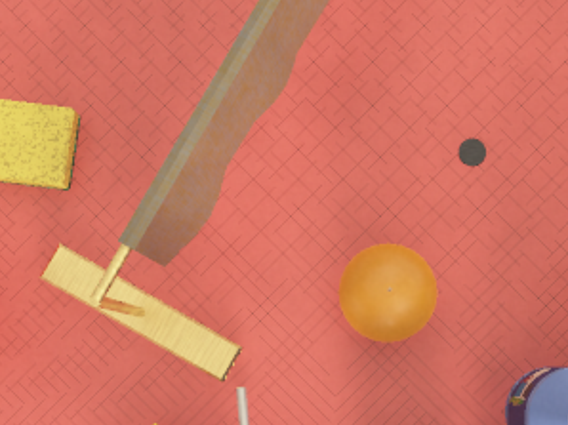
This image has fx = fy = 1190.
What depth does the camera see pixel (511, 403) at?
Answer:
roughly 85.5 cm
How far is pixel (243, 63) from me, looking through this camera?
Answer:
roughly 74.7 cm
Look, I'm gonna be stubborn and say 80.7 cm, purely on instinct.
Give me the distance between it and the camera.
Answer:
roughly 74.7 cm
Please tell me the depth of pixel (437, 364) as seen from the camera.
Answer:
roughly 89.2 cm
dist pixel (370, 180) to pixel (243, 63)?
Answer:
roughly 20.1 cm
